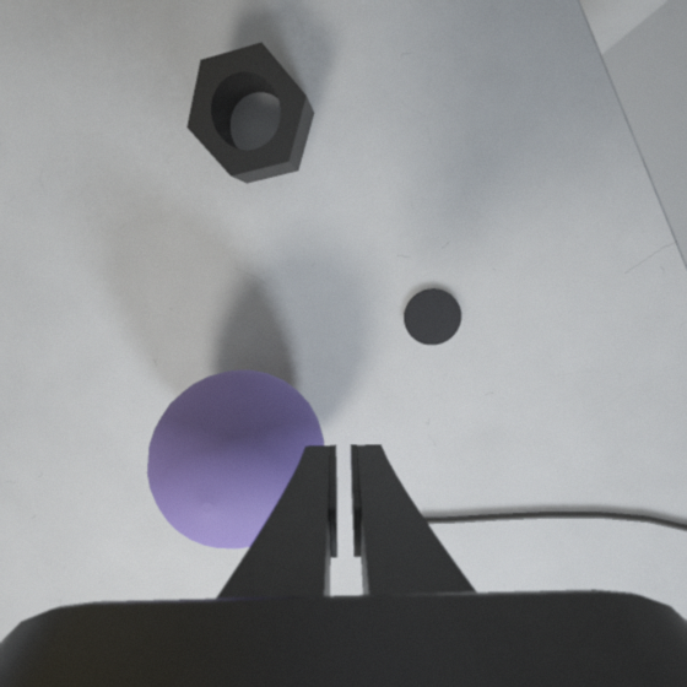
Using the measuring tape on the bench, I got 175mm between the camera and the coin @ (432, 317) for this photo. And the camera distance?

175mm.

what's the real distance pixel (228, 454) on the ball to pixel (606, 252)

163mm.

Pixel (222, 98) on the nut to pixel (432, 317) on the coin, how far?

116mm.

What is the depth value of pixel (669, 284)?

167mm.

